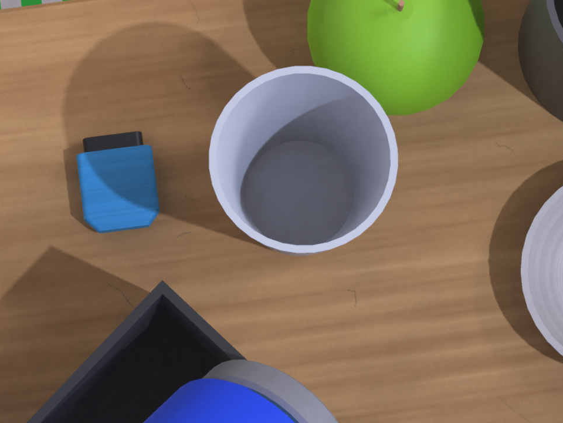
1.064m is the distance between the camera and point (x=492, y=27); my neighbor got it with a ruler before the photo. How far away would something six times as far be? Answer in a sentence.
It works out to 6.384m.

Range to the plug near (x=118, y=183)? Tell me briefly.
Depth: 1.043m.

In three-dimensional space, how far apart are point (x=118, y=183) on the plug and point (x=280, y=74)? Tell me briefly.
Straight line: 0.104m.

